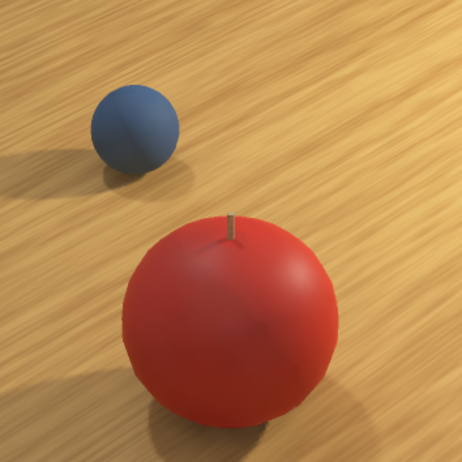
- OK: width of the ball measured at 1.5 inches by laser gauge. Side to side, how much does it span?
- 1.5 inches
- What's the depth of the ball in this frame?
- 28.3 inches
